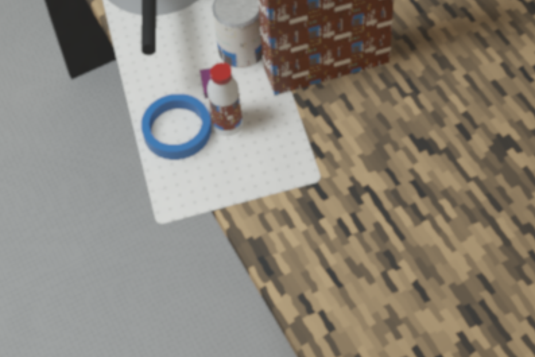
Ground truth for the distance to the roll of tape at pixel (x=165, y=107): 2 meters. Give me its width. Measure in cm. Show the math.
Distance from the camera: about 200.0 cm (from the question)
Endpoints: (144, 134), (209, 118)
Apparent span = sqrt((209 - 144)^2 + (134 - 118)^2) = 67 px
Focal length: about 1110 px
Real span = distance from the camera * apparent span / focal length = 200.0 * 67 / 1110 = 12.1 cm
